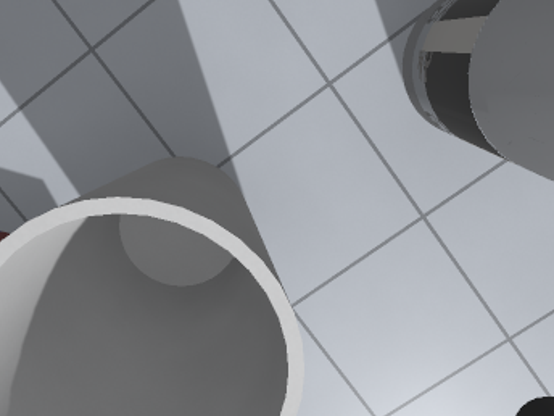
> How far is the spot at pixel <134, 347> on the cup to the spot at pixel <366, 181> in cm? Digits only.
9.5
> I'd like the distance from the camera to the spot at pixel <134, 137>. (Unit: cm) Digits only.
23.5
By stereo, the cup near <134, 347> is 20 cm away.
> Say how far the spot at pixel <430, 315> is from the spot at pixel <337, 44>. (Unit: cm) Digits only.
9.8
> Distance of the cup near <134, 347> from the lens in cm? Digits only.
20
